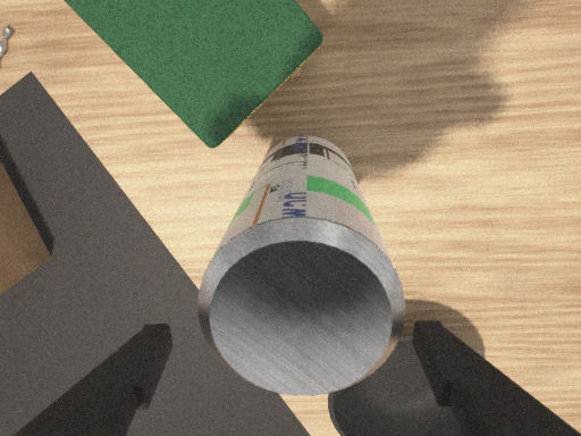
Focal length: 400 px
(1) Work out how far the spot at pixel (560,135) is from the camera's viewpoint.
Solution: 20.8 cm.
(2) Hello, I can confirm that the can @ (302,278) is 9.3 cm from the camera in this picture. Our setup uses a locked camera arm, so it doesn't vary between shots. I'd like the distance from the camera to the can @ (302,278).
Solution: 9.3 cm.
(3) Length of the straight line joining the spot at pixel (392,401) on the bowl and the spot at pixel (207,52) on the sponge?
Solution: 24.3 cm.
